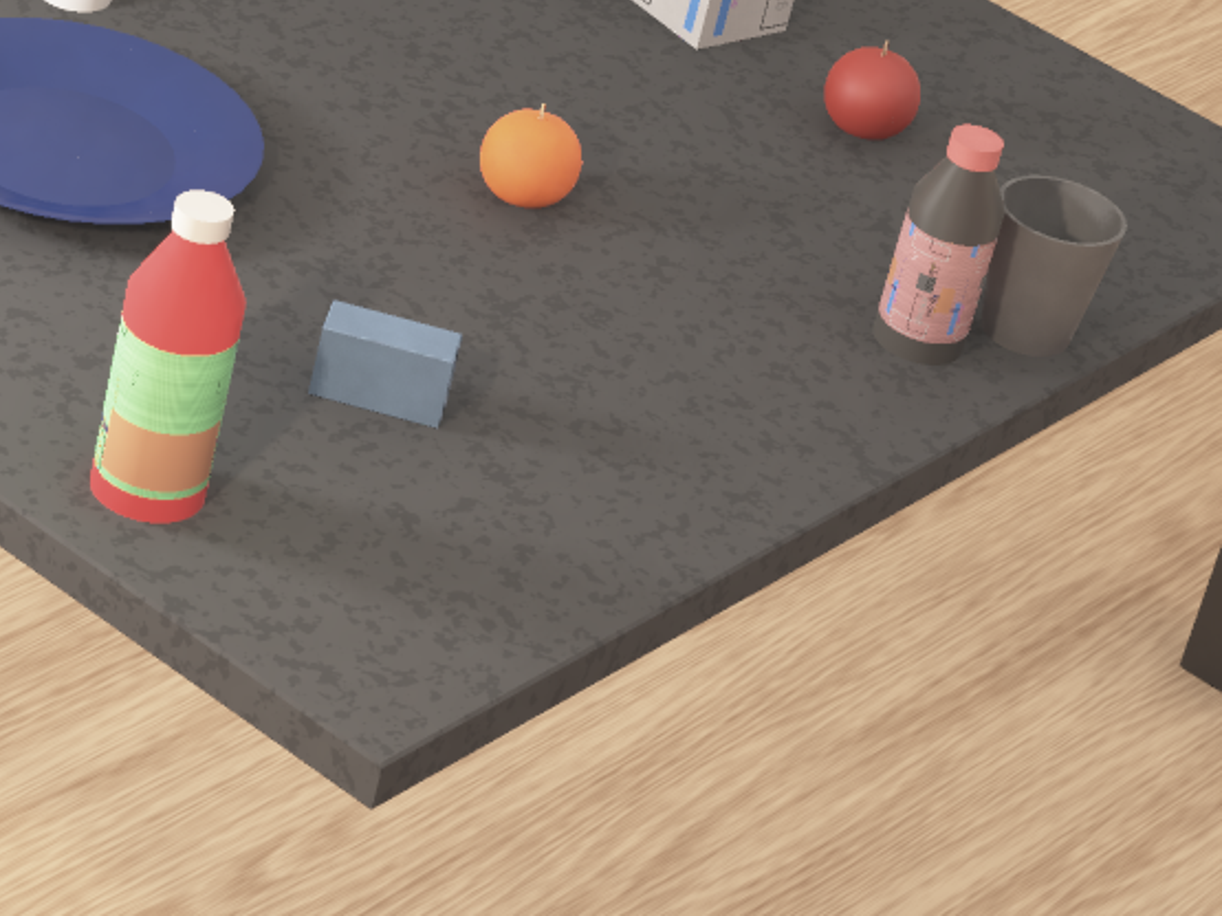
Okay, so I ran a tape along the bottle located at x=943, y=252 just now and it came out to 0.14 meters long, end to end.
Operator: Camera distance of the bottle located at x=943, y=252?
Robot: approx. 2.61 meters
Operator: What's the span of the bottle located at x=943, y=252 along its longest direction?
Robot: 0.14 meters
